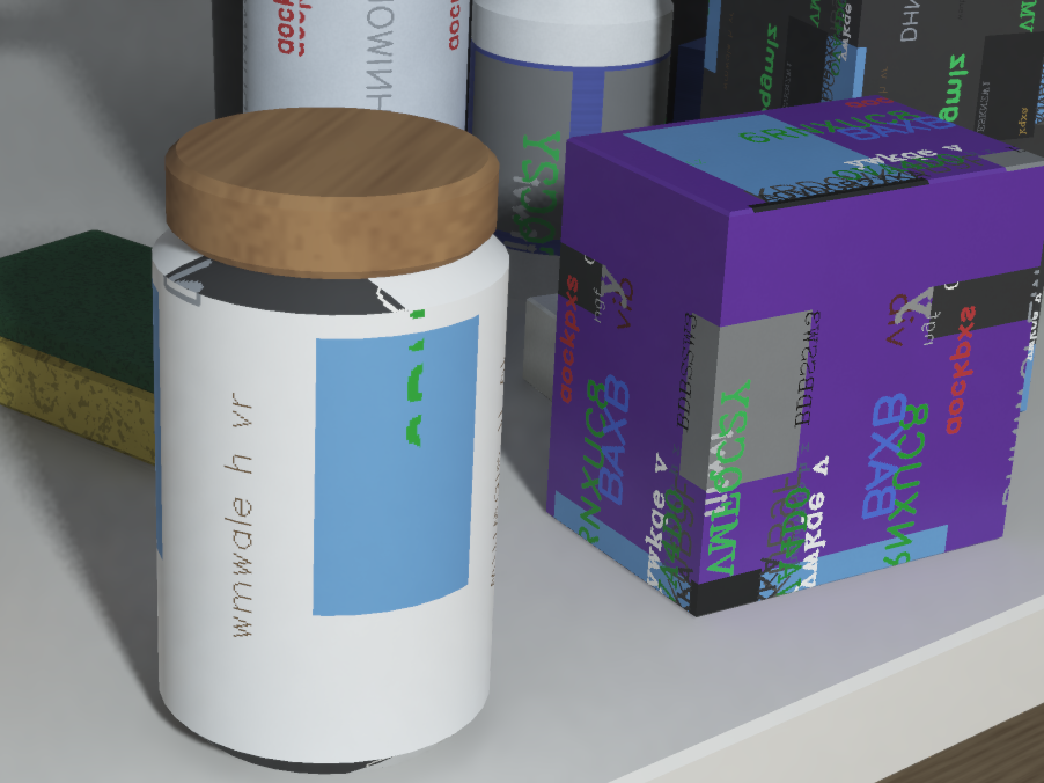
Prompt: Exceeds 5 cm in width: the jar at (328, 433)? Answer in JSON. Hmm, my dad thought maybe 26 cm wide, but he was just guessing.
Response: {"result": true}

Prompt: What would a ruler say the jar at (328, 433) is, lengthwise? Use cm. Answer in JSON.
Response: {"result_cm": 13}

